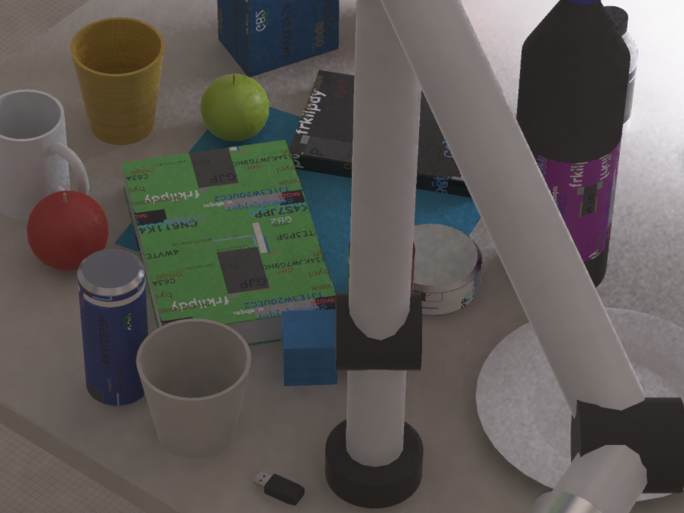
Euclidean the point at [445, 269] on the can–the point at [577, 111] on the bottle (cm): 20
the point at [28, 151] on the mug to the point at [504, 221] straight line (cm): 73
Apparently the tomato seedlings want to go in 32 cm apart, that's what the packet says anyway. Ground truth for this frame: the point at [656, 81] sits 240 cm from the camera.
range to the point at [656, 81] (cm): 240
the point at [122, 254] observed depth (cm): 202
